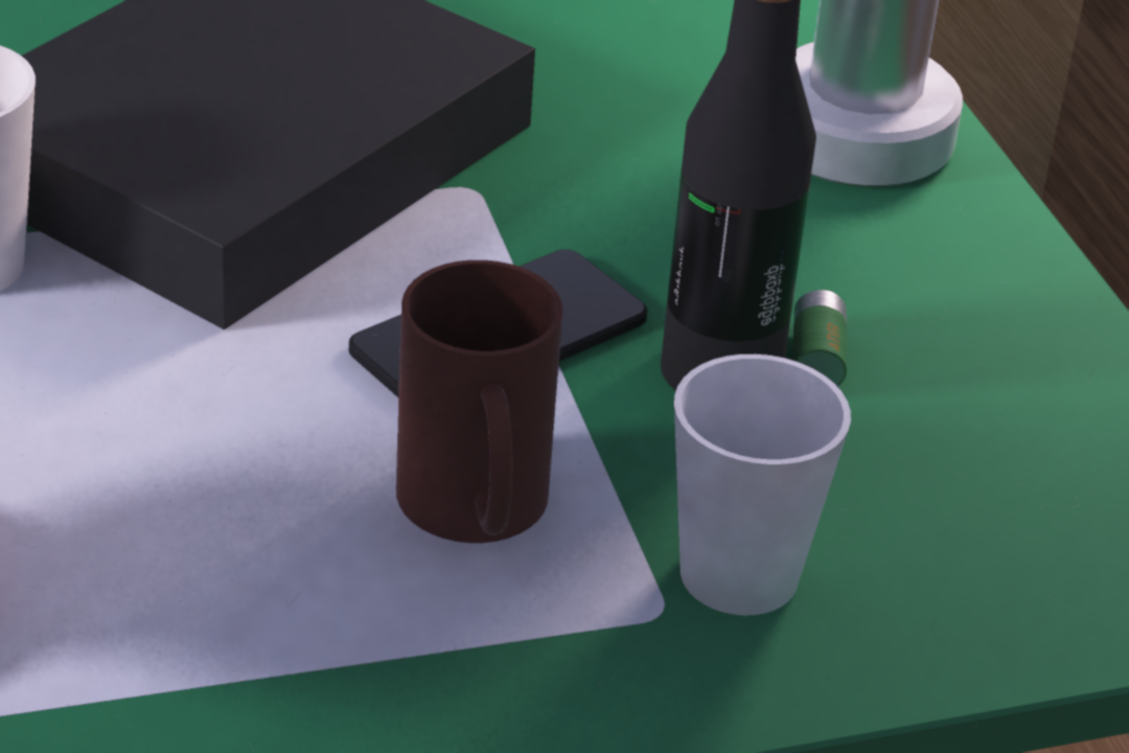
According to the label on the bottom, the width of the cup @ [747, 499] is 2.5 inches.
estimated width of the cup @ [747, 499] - 2.5 inches
